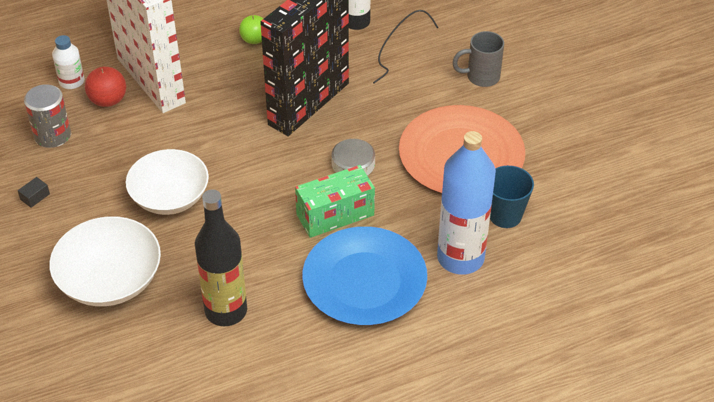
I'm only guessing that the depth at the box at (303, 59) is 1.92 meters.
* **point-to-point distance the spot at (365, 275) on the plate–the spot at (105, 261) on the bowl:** 0.48 meters.
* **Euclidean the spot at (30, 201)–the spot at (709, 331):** 1.27 meters.
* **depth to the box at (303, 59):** 2.41 meters.
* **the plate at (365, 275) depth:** 2.27 meters.
